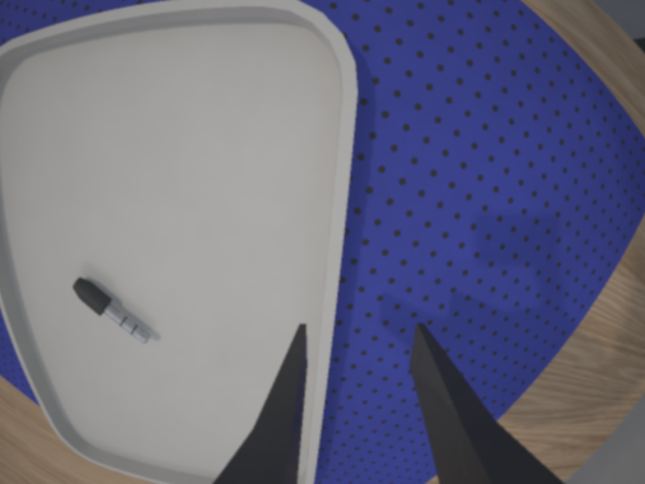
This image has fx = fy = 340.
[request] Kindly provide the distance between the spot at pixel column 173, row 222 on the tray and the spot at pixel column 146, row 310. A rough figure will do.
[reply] Approximately 5 centimetres.
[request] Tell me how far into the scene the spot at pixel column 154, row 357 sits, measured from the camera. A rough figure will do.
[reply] Approximately 17 centimetres.
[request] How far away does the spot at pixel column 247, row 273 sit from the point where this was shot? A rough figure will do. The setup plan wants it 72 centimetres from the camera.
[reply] Approximately 16 centimetres.
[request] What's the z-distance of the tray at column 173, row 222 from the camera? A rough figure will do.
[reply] Approximately 15 centimetres.
